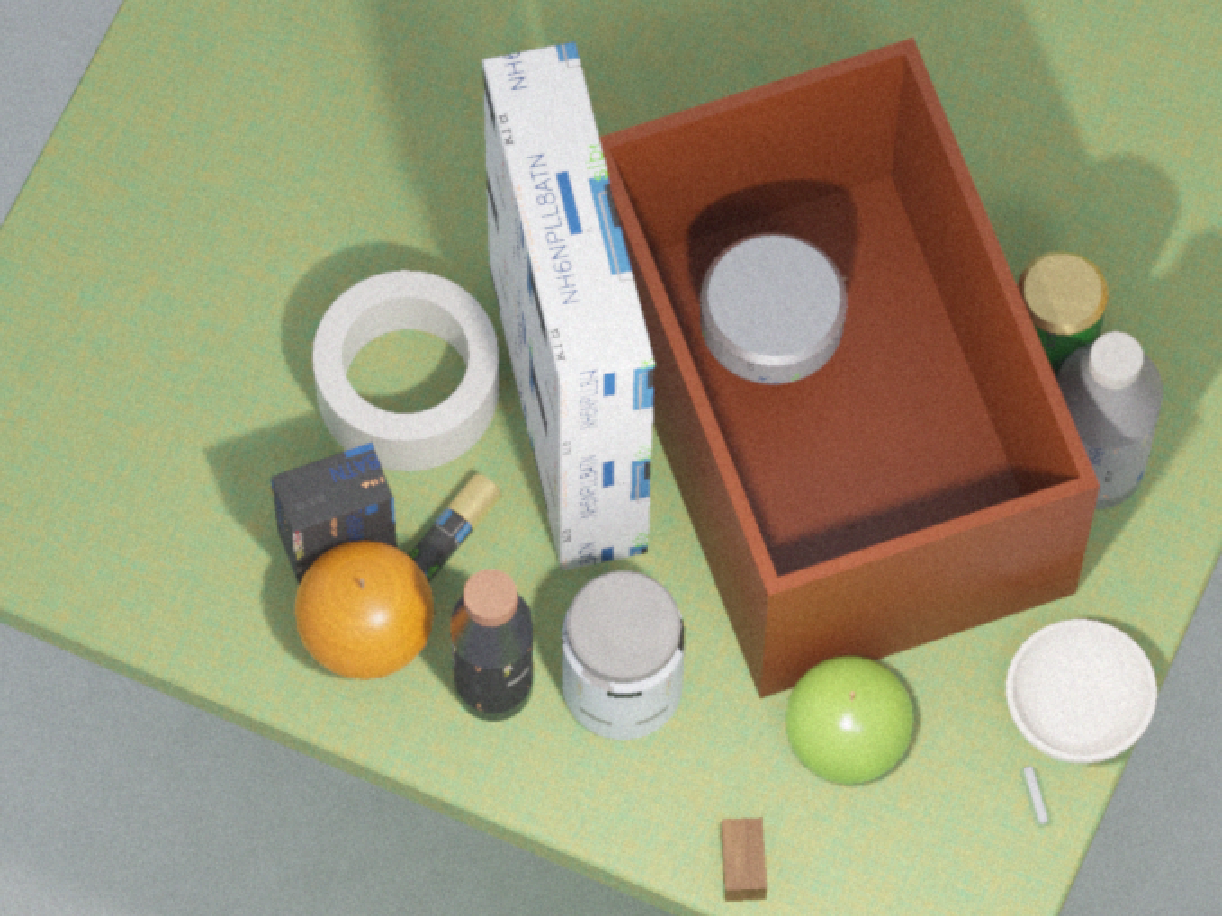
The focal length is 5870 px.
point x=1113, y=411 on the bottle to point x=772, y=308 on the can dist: 0.21 m
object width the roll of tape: 0.11 m
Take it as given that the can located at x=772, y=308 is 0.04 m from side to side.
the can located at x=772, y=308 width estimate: 0.04 m
